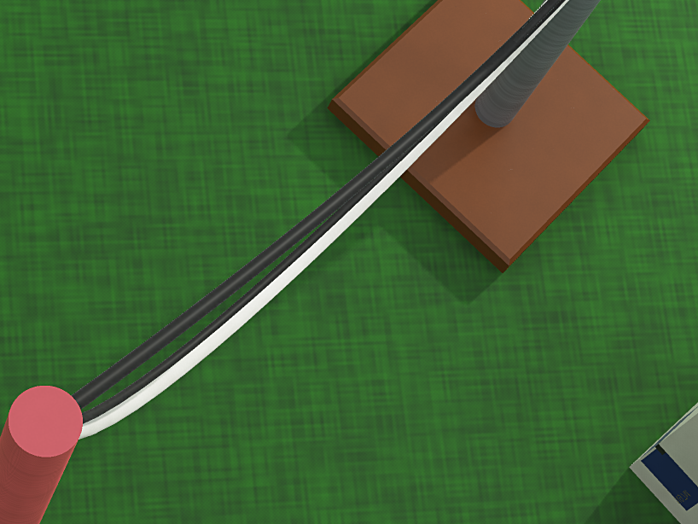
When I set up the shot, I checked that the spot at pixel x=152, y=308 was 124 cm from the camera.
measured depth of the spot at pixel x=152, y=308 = 124 cm
